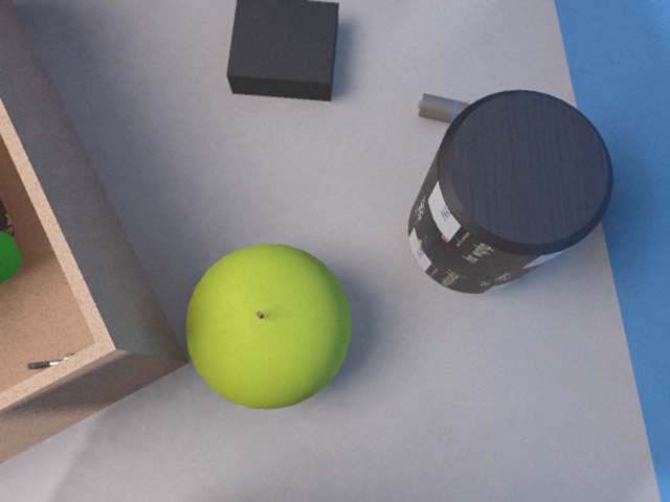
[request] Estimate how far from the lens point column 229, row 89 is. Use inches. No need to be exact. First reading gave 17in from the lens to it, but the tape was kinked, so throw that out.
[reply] 15
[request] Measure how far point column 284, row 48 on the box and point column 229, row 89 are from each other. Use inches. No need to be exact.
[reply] 2
